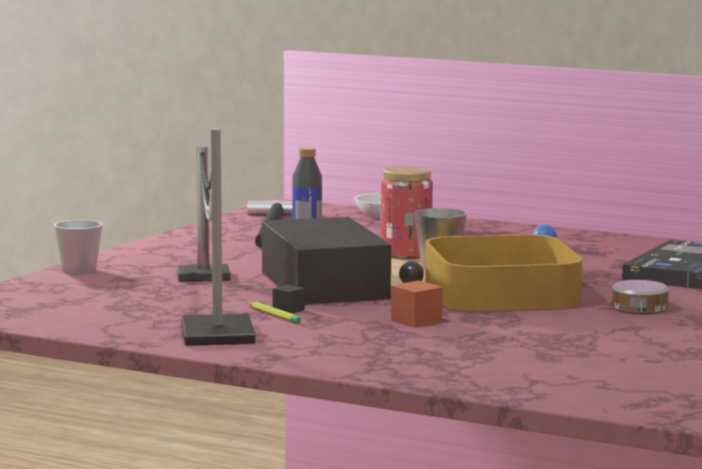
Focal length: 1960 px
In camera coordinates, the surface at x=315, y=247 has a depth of 292 cm.
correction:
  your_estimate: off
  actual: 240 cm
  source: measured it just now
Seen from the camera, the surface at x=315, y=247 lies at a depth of 240 cm.
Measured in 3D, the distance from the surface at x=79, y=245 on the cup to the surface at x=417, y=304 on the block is 51 cm.
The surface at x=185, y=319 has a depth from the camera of 228 cm.
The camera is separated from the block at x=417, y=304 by 229 cm.
